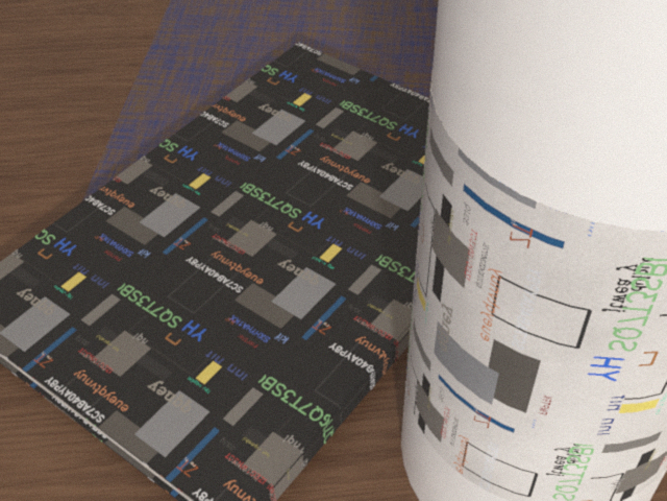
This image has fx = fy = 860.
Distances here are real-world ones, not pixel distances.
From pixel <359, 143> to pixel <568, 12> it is 26 centimeters.
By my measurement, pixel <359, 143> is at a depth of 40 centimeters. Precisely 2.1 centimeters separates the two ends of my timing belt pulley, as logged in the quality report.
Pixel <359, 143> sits 40 centimeters from the camera.
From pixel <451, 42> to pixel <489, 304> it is 6 centimeters.
